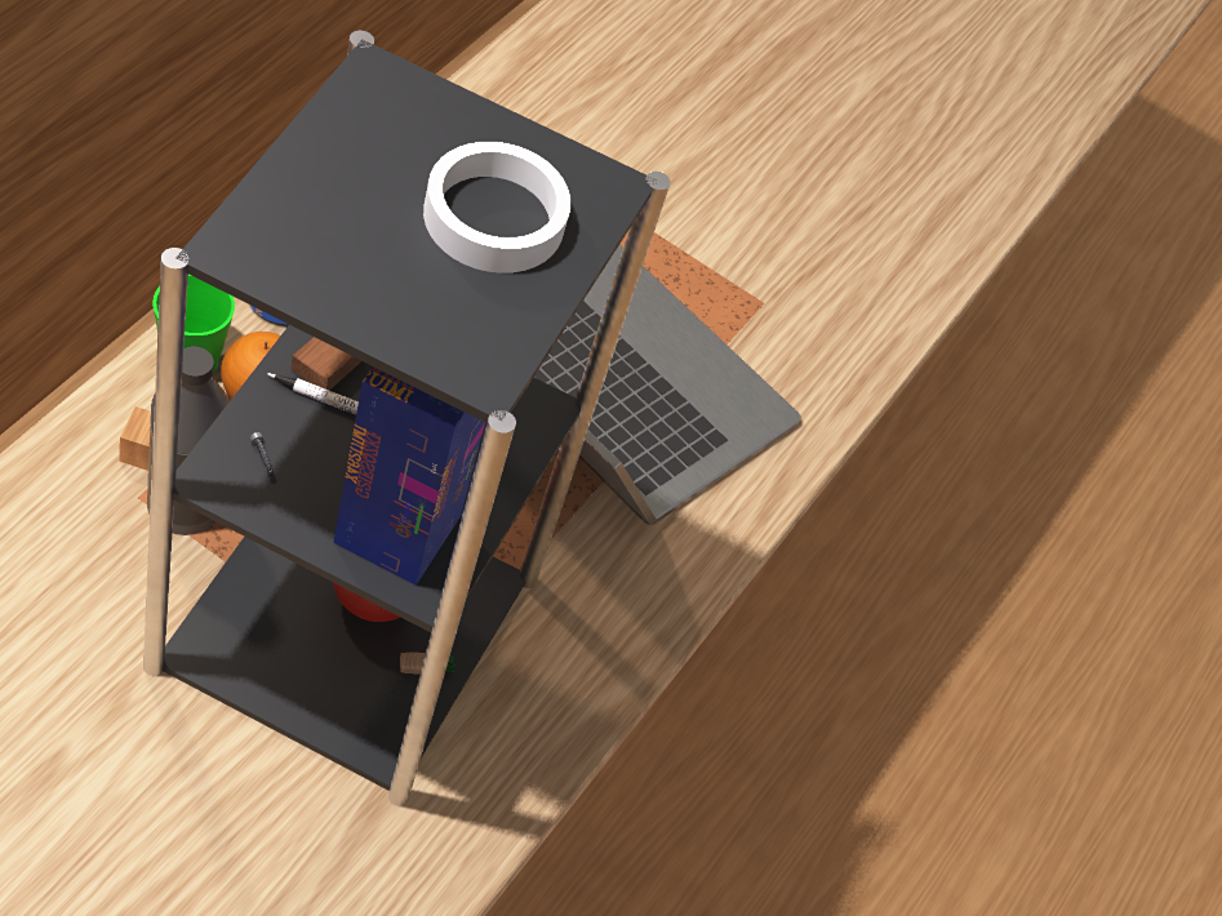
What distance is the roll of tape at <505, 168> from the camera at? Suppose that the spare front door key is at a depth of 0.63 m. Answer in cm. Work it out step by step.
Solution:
Actual size ≈ 9.2 cm
Endpoints: (427, 192), (566, 222)
Apparent size = √((566 - 427)² + (222 - 192)²) = 142 px
Focal length ≈ 2010 px
Depth = focal length · actual size / apparent size = 2010 · 9.2 / 142 = 130.2 cm
